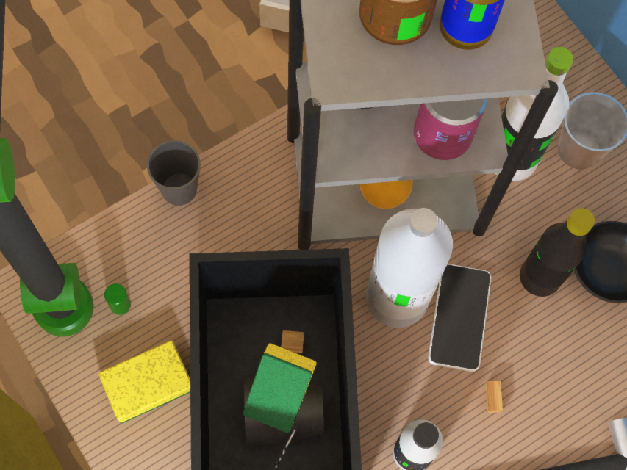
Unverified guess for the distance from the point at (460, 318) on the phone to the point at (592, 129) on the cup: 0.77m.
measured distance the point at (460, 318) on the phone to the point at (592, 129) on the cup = 0.35m
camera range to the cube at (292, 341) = 1.51m
